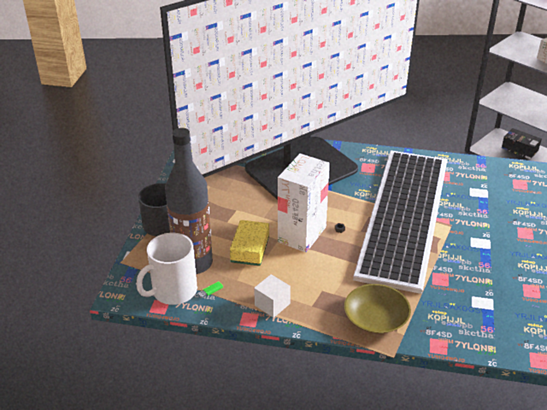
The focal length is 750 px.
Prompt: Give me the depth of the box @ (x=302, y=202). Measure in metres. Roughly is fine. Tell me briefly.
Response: 1.4 metres.

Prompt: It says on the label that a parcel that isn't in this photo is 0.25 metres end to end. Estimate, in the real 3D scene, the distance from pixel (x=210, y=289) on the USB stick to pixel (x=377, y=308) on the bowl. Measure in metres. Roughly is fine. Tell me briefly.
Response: approx 0.3 metres

